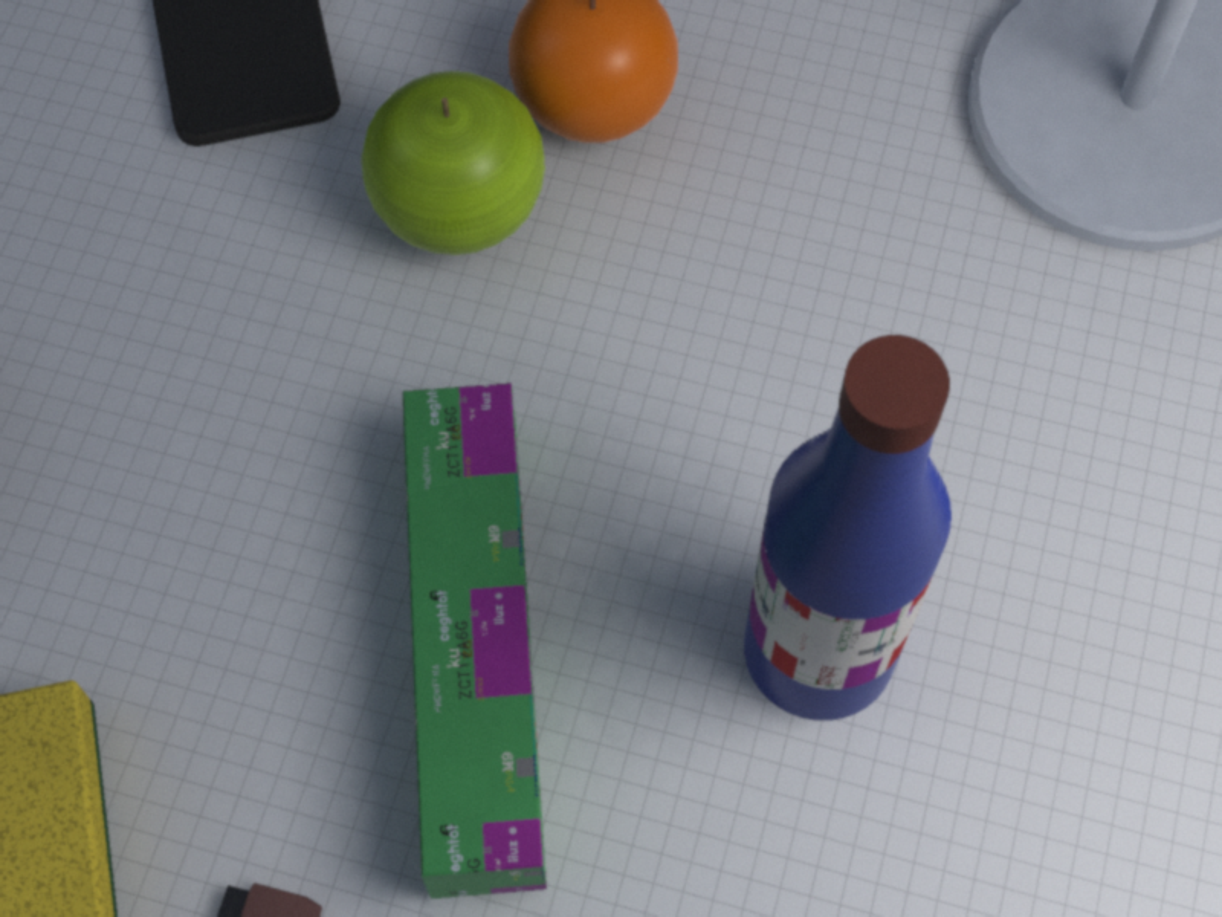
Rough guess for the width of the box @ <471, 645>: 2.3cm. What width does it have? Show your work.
Distance ≈ 71.5 cm
Edge pixels: (412, 644), (528, 637)
Apparent size = √((528 - 412)² + (644 - 637)²) = 116 px
Focal length ≈ 1920 px
Actual size = distance · apparent size / focal length = 71.5 · 116 / 1920 = 4.3 cm
